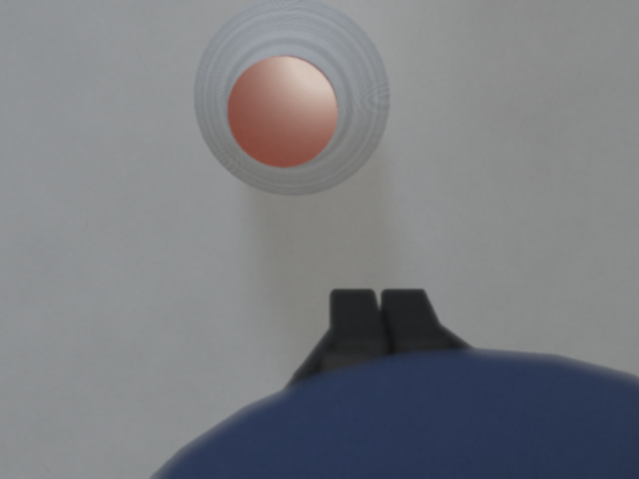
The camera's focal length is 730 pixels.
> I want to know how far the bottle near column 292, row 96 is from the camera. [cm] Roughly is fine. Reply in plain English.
It's 20 centimetres away.
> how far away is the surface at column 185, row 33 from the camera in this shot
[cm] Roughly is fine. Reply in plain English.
That's 33 centimetres.
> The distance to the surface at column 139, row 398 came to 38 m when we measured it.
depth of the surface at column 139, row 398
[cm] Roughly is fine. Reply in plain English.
I think there's been a mix-up: it looks like 38 centimetres, not 38 m.
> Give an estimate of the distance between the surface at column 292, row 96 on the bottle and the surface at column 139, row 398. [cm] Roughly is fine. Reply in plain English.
Close to 23 centimetres.
